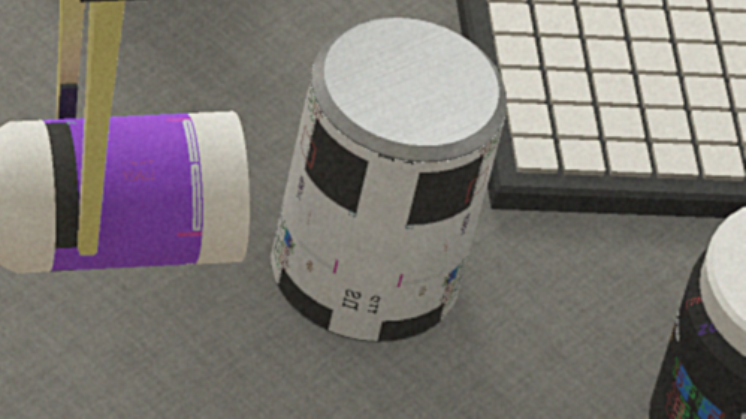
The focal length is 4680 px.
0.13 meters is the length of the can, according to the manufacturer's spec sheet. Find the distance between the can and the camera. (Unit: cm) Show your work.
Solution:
Actual size = 13.0 cm, as given
Opposite edges: (353, 339), (424, 21)
Size in the image = √((424 - 353)² + (339 - 21)²) = 326 px
Distance = focal length × actual size / size in the image = 4680 × 13.0 / 326 = 186.6 cm
